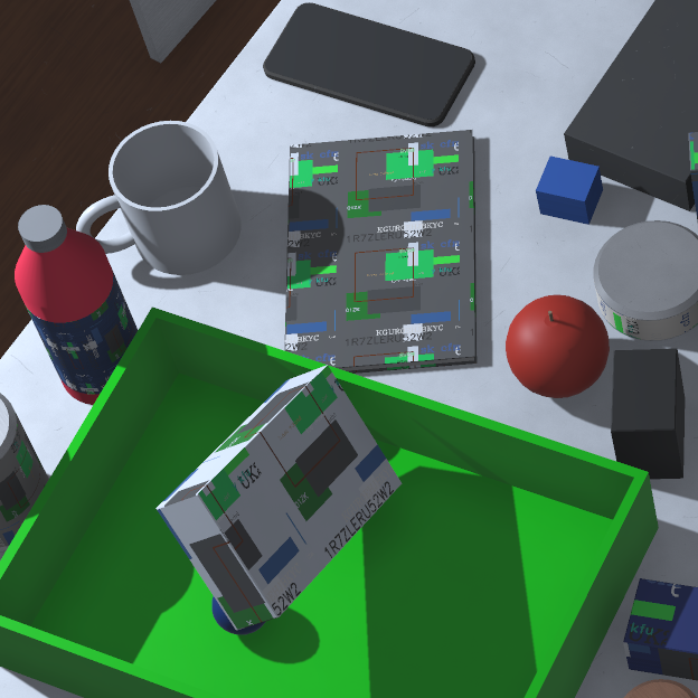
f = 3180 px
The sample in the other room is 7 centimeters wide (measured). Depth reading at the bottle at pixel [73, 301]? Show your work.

True span ≈ 6.2 cm
Edge pixels: (33, 319), (116, 281)
Span in pixels = √((116 - 33)² + (319 - 281)²) = 91 px
Depth = focal length × true span / span in pixels = 3180 × 6.2 / 91 = 216.7 cm
